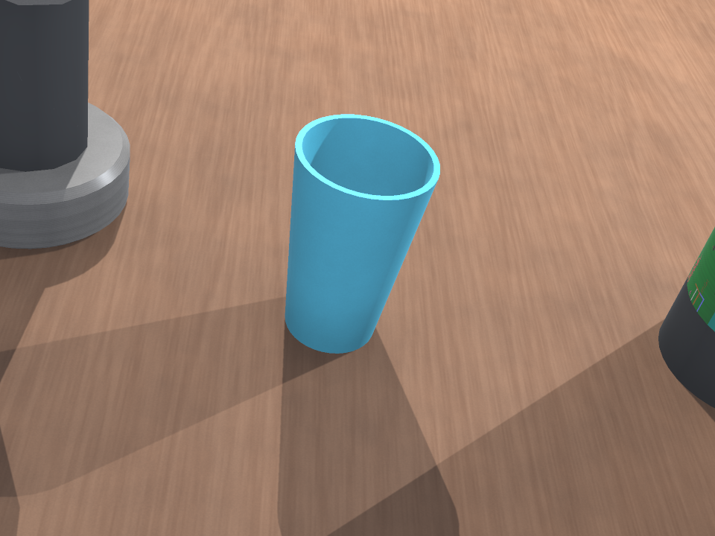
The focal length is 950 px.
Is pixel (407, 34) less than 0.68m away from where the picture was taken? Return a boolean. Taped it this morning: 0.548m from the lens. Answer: true
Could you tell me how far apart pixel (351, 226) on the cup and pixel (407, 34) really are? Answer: 0.28m
